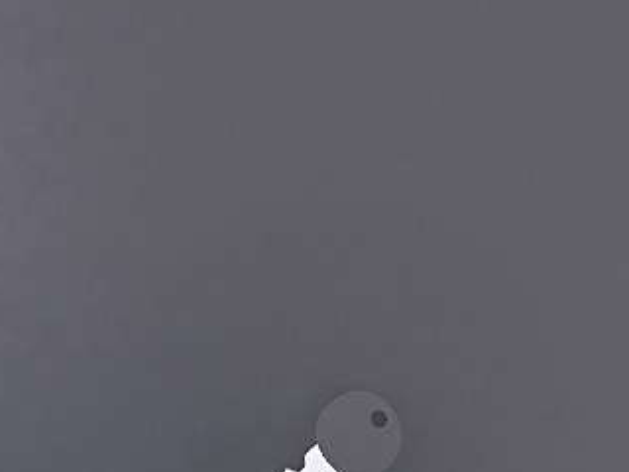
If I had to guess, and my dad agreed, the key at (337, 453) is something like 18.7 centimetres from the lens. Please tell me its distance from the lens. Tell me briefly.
Relative to the camera, the key at (337, 453) sits at a depth of 21.8 centimetres.
